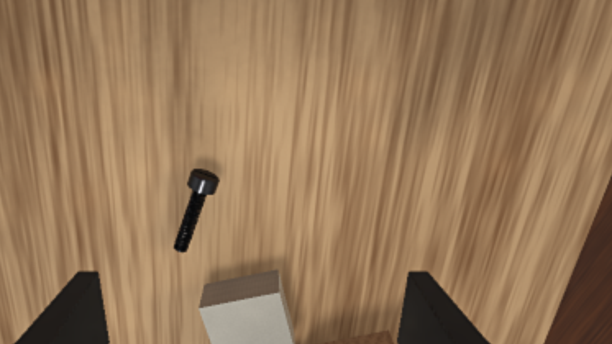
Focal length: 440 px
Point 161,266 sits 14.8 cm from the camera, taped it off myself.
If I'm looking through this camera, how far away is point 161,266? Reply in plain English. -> That's 14.8 cm.
